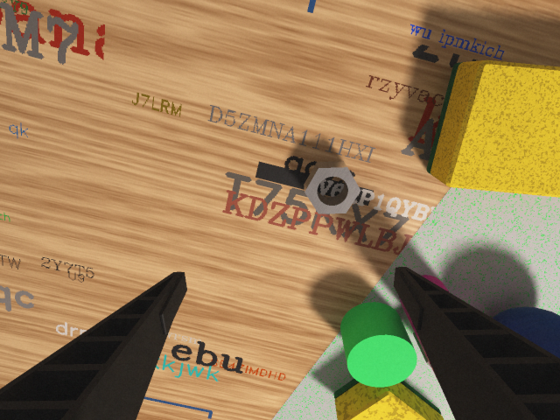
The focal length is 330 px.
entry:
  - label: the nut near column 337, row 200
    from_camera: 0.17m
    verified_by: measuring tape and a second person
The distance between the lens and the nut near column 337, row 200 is 0.17m.
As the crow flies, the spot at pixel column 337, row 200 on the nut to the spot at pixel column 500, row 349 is 0.12m.
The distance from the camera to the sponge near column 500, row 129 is 0.14m.
